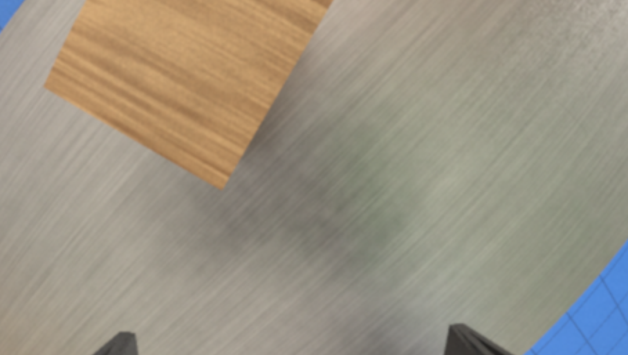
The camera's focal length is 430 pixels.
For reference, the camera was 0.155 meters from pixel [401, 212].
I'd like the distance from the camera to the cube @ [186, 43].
Roughly 0.089 meters.
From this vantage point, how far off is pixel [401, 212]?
0.155 meters.
